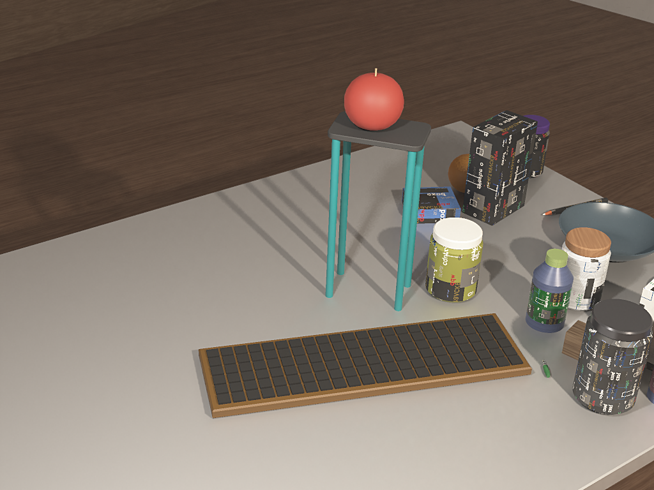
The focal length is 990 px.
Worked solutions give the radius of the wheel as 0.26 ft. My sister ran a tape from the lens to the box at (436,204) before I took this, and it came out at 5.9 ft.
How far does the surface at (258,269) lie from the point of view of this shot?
5.4 ft from the camera.
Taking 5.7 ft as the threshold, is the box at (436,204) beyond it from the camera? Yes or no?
Yes
